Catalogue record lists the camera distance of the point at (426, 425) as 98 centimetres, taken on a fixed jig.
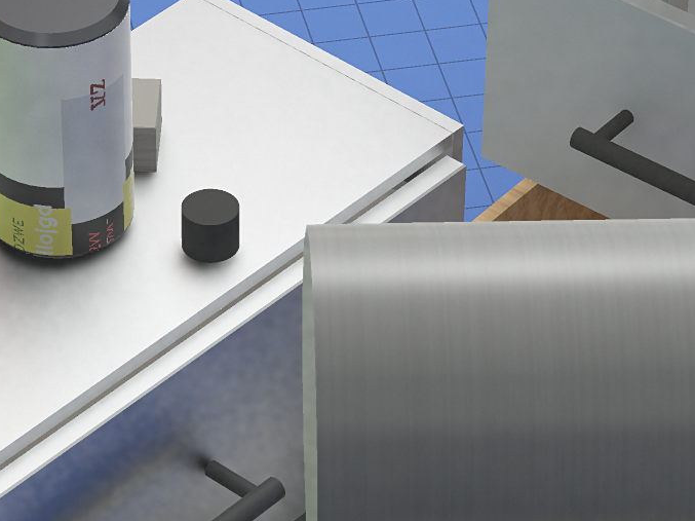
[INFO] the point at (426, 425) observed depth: 98 centimetres
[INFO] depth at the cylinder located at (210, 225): 154.6 centimetres
